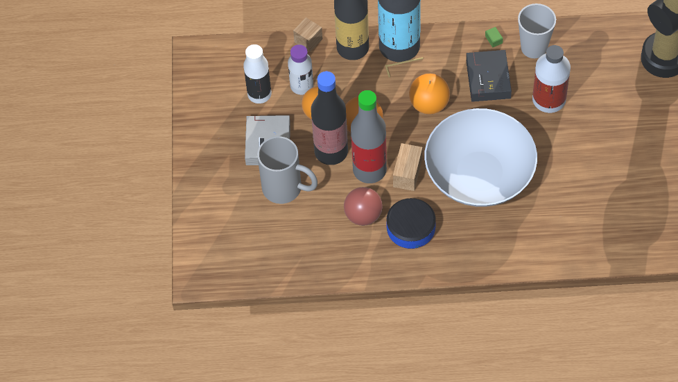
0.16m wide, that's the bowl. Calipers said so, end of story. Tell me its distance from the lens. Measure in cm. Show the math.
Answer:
Actual span ~ 16.0 cm (your figure)
Edge pixels: (443, 120), (517, 194)
Apparent span = sqrt((517 - 443)**2 + (194 - 120)**2) = 105 px
Focal length ~ 1830 px
Distance from the camera = focal length * actual span / apparent span = 1830 * 16.0 / 105 = 278.9 cm
